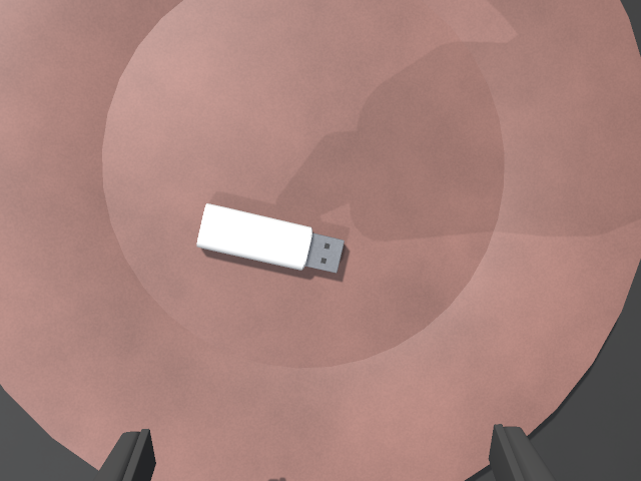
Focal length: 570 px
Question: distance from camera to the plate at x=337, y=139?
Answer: approx. 209 mm

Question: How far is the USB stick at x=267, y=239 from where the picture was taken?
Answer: approx. 198 mm

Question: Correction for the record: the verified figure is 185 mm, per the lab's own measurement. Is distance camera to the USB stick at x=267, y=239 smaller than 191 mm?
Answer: yes

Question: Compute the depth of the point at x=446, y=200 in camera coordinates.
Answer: approx. 201 mm

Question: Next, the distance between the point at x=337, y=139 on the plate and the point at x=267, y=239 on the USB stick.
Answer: approx. 42 mm

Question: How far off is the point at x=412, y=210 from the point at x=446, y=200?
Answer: approx. 13 mm

